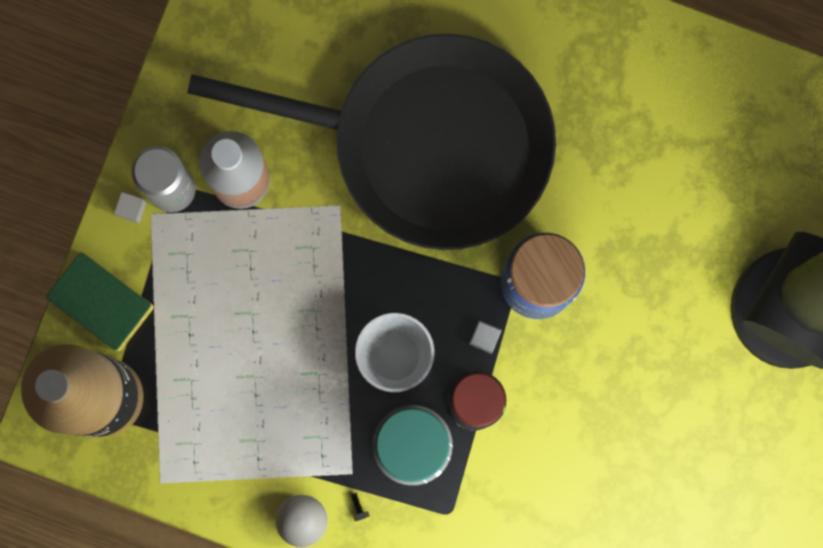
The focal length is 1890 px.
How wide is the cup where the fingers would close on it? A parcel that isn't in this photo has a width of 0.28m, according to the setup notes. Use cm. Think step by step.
Distance from the camera ≈ 202.7 cm
Edges: (356, 352), (433, 352)
Size in pixels = 433 − 356 = 77 px
True size = distance from the camera × size in pixels / focal length = 202.7 × 77 / 1890 = 8.3 cm
